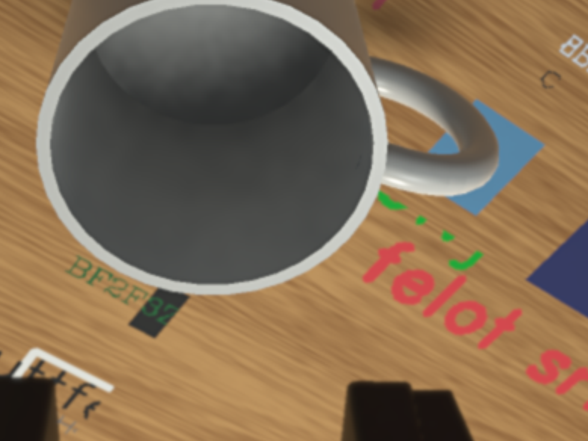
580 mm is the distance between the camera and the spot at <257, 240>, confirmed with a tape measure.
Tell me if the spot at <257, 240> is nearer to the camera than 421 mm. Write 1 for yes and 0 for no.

0

